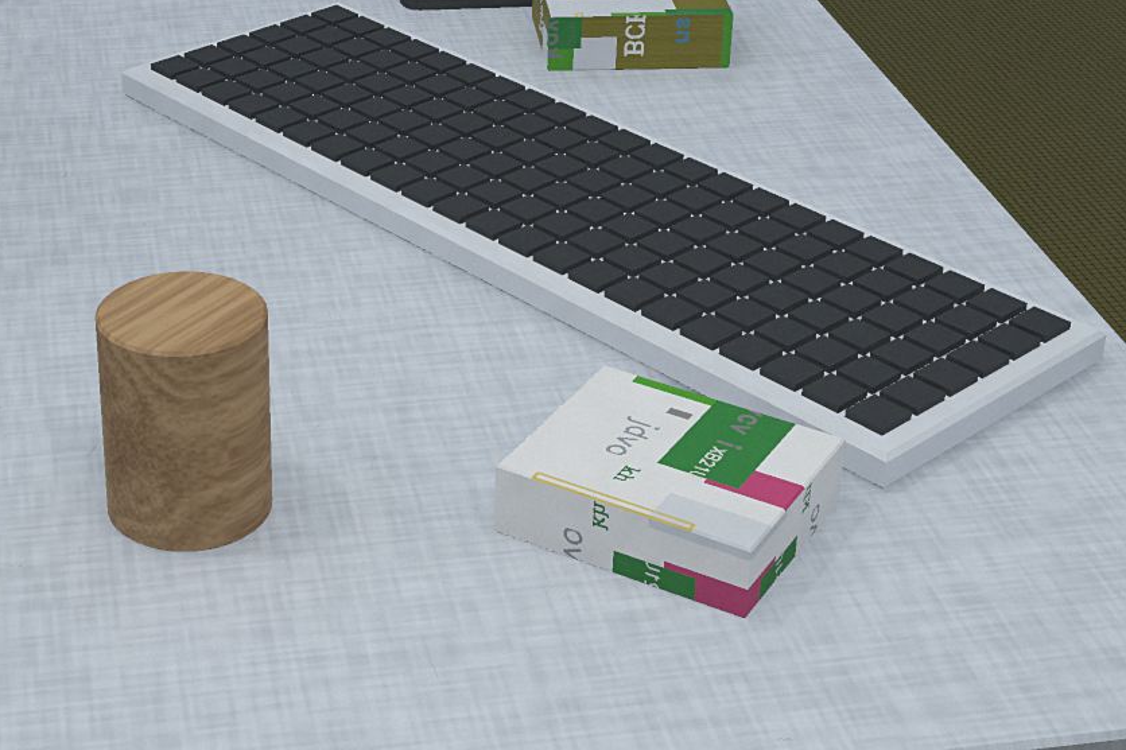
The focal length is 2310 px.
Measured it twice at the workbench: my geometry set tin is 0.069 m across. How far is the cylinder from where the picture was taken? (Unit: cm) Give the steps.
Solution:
Physical span: about 5.3 cm
Edge pixels: (102, 414), (270, 408)
Span in pixels = sqrt((270 - 102)^2 + (414 - 408)^2) = 168 px
Distance = focal length * physical span / span in pixels = 2310 * 5.3 / 168 = 72.9 cm
